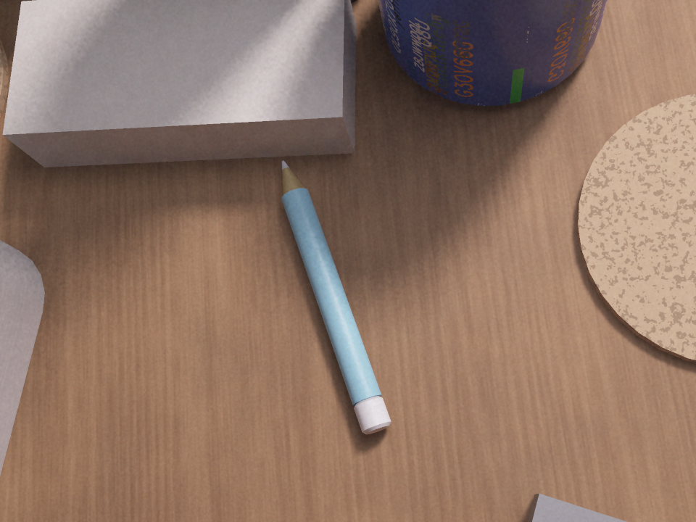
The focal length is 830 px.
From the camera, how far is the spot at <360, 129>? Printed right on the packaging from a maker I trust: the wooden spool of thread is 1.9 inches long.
11.9 inches
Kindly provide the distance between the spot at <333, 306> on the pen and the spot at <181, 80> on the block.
3.7 inches
